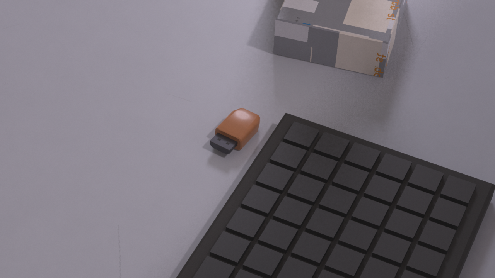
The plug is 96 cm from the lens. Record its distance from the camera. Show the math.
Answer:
Distance from the camera: about 96.0 cm (given)
So the depth is 96.0 cm.
